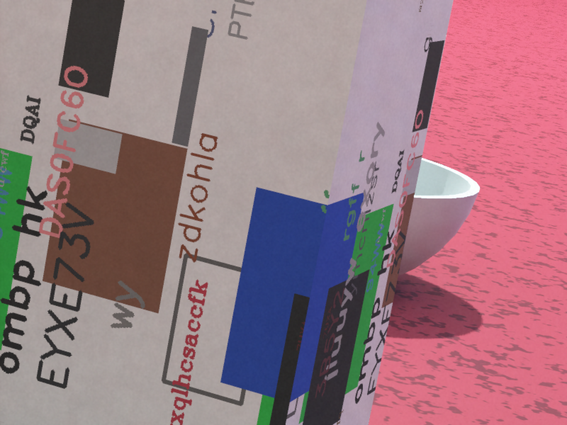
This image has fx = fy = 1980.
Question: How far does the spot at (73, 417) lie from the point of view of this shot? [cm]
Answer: 39.5 centimeters

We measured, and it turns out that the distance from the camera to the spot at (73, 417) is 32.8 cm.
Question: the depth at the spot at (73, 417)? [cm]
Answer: 32.8 centimeters

